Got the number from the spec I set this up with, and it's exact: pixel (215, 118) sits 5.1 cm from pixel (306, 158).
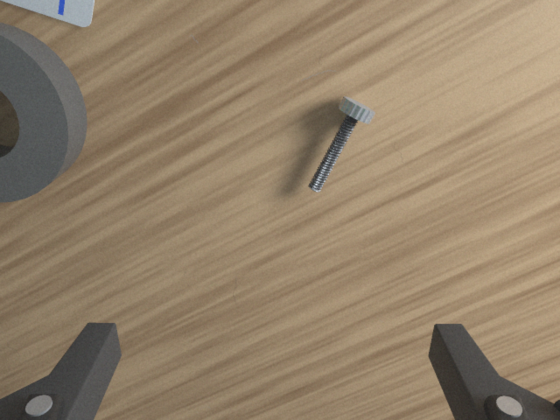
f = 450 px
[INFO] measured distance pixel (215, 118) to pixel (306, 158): 5.1 cm
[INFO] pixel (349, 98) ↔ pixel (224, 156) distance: 7 cm
